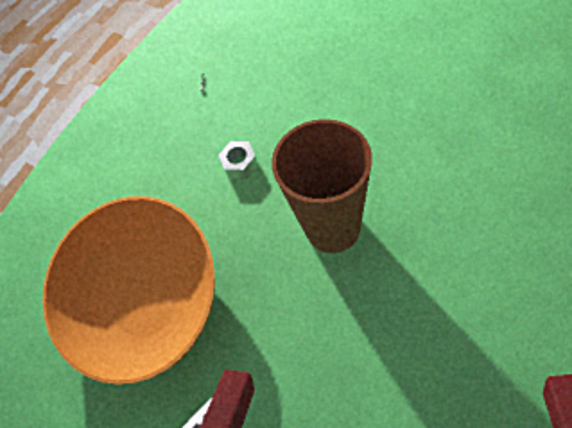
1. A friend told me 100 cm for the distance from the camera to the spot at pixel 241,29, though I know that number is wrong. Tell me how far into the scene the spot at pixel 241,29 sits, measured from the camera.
56.7 cm
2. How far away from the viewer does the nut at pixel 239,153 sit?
46.5 cm
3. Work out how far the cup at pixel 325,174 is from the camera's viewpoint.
39 cm
